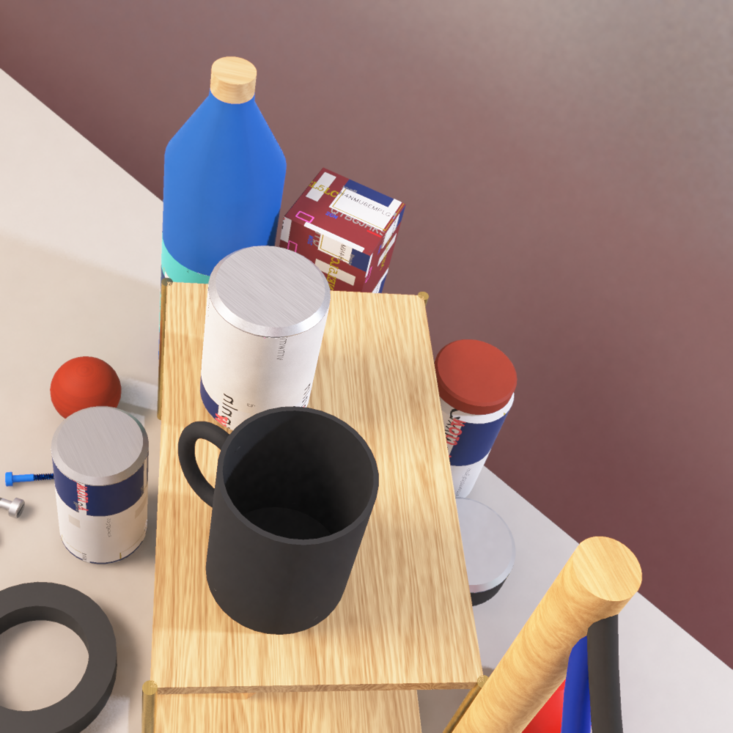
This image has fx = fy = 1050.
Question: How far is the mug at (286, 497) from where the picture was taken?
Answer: 0.65 meters from the camera.

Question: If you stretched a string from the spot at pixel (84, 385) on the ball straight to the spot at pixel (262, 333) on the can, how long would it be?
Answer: Just about 0.28 meters.

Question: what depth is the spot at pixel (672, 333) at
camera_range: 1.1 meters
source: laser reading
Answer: Depth: 1.1 meters.

